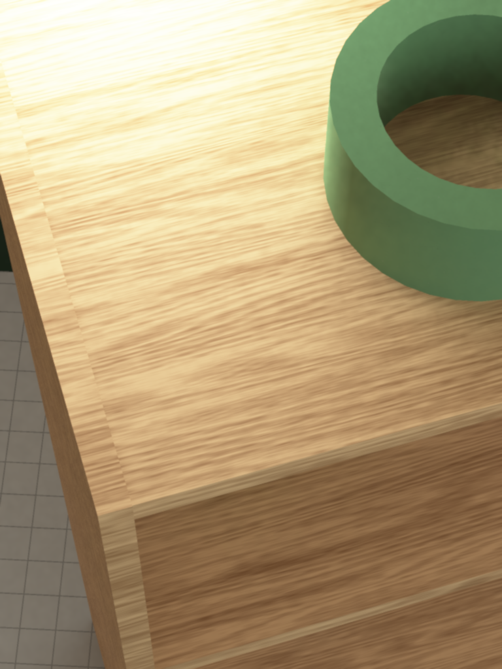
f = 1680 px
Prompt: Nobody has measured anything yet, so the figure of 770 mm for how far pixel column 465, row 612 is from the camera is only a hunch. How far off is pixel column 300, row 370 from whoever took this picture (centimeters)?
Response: It's 59.2cm away.

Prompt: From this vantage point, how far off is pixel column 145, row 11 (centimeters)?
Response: 66.9cm, roughly.

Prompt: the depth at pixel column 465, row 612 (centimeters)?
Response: Close to 93.3cm.

